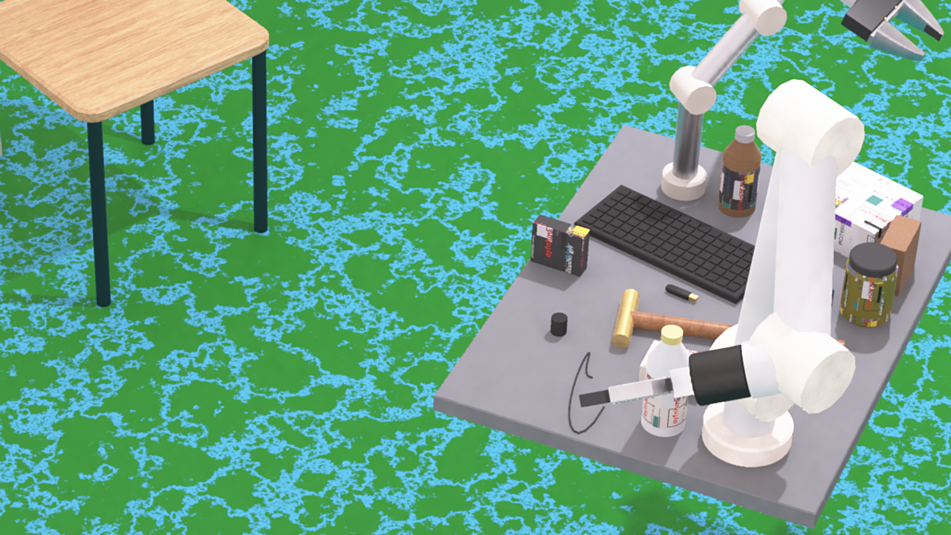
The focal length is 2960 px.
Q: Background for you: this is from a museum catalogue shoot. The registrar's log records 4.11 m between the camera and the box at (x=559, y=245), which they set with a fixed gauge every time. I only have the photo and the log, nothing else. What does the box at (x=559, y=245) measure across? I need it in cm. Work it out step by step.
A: Distance from the camera = 411.0 cm (from the question)
Opposite edges: (532, 237), (587, 254)
Span in pixels = √((587 - 532)² + (254 - 237)²) = 58 px
True span = distance from the camera · span in pixels / focal length = 411.0 · 58 / 2960 = 8.1 cm
